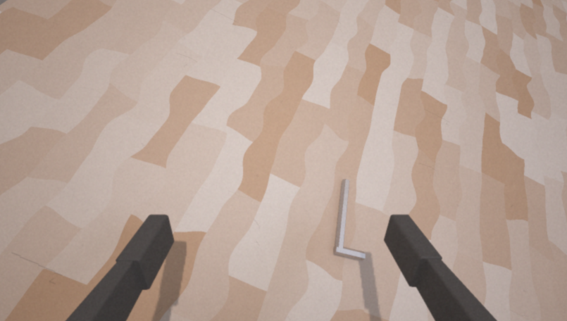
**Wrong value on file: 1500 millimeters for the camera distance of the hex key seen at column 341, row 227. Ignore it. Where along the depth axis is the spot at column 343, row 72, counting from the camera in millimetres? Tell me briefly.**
Its depth is about 199 millimeters.

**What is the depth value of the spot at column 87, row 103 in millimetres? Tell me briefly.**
Depth: 142 millimeters.

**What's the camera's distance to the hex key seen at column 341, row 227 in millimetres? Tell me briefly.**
Roughly 145 millimeters.

